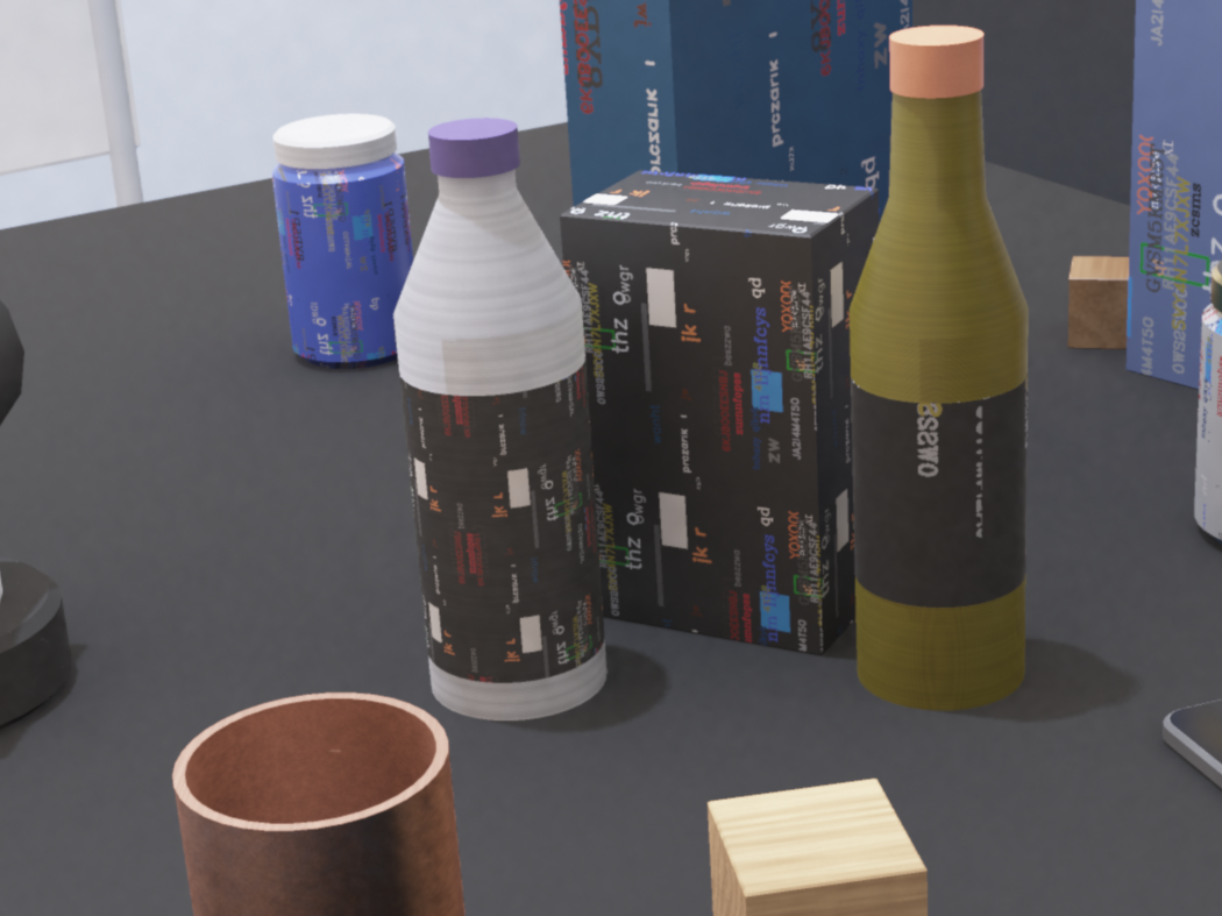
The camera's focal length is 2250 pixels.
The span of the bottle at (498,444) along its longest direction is 21cm.
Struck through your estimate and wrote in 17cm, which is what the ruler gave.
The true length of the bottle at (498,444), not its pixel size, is 17cm.
